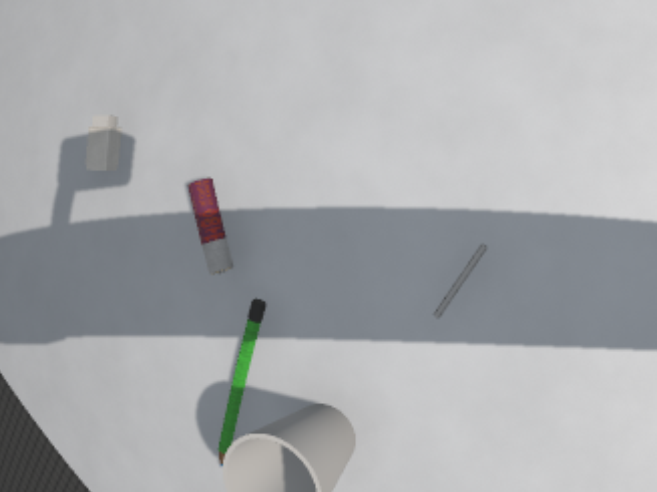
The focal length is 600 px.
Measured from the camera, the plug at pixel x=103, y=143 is 45.8 cm away.
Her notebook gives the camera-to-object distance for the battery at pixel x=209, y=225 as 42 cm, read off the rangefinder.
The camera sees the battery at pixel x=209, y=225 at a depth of 42 cm.
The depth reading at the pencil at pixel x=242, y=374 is 42.9 cm.
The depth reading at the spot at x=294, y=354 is 42 cm.
